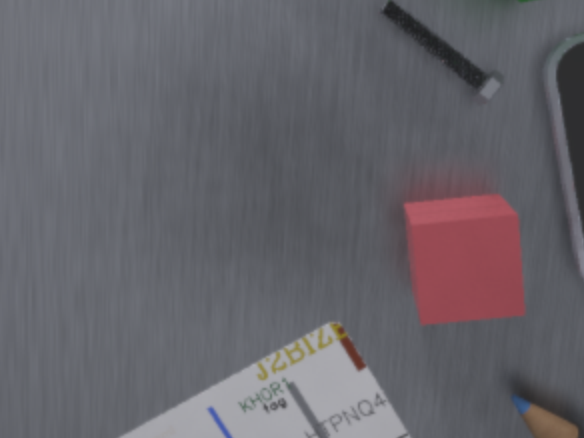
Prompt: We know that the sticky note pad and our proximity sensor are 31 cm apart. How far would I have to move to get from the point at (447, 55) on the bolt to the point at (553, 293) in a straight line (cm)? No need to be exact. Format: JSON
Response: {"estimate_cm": 8}

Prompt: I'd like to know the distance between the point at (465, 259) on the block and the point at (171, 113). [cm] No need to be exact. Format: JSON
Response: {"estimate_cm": 10}

